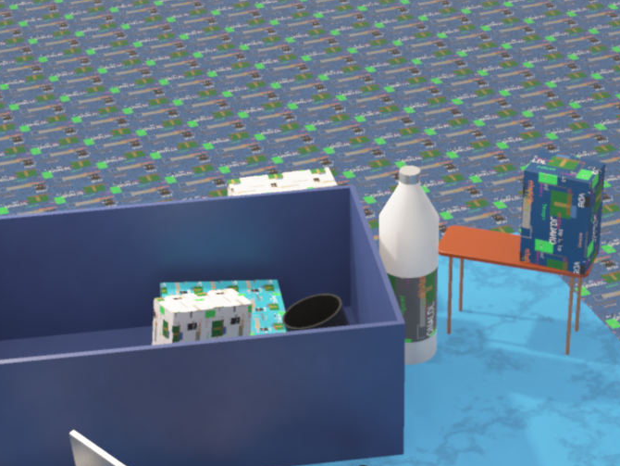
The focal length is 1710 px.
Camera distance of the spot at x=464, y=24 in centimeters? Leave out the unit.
569
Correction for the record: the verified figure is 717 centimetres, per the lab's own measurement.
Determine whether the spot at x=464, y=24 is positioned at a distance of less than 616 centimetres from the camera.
nope
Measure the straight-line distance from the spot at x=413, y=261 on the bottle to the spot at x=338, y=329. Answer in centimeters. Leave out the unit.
33
